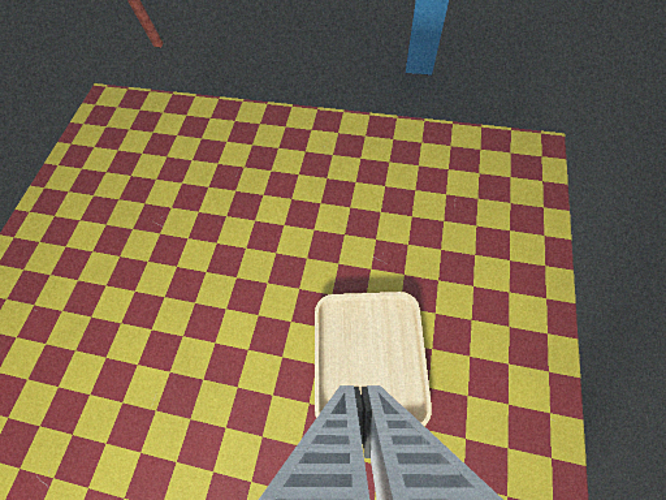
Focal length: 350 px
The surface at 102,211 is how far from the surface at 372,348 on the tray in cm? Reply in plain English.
From the surface at 372,348 on the tray to the surface at 102,211 it is 39.9 cm.
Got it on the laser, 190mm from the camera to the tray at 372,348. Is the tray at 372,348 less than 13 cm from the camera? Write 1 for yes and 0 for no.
0
